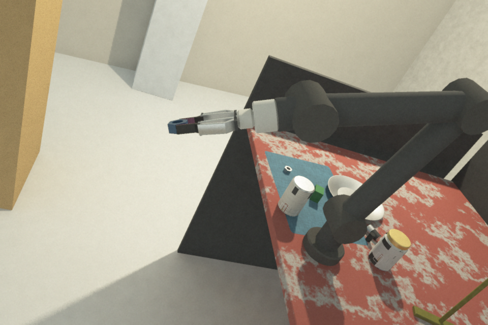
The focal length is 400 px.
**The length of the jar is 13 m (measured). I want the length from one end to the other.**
13 m can't be right. It looks like about 12.8cm.

